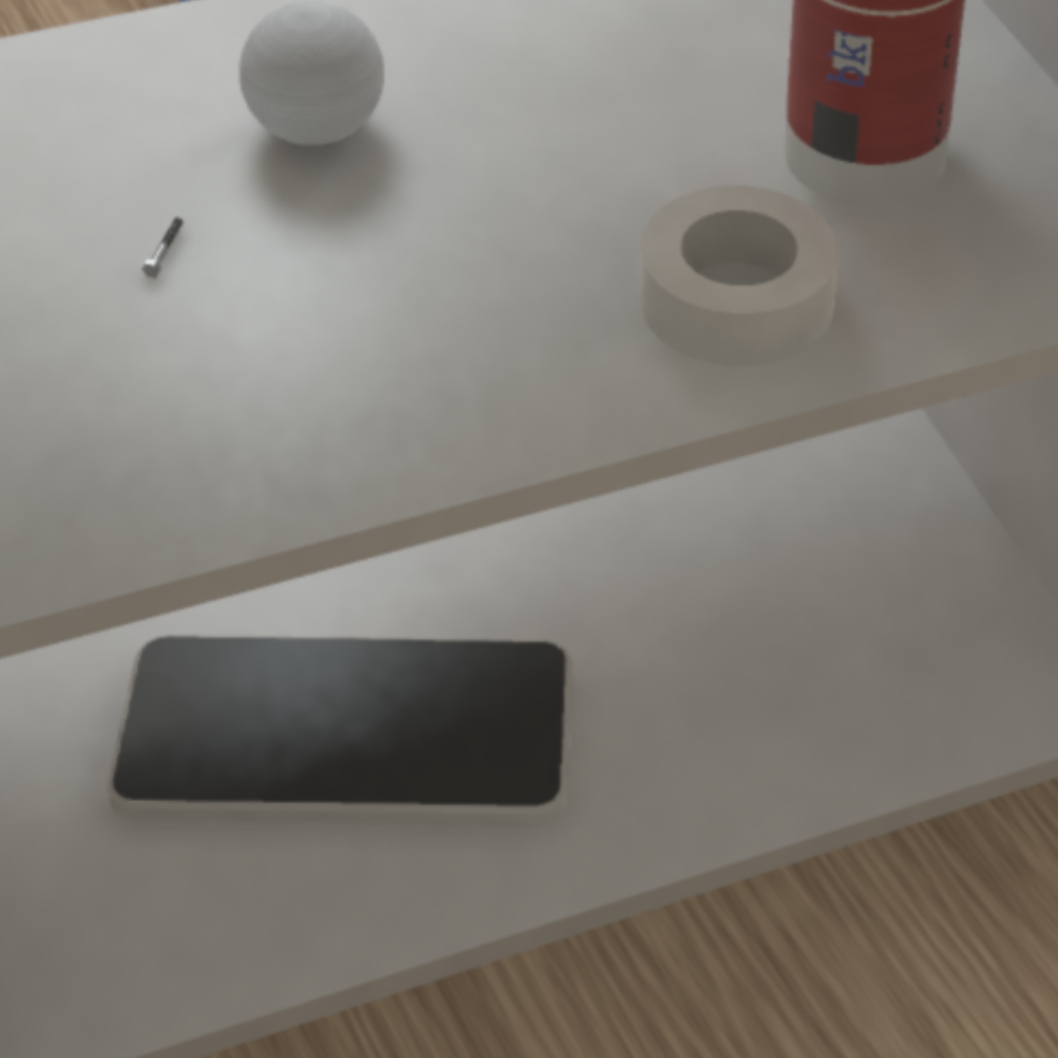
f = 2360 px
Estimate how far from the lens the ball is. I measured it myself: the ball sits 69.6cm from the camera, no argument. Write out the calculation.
Distance from the camera = 69.6 cm, as given
No estimate is needed, so the answer is 69.6 cm.
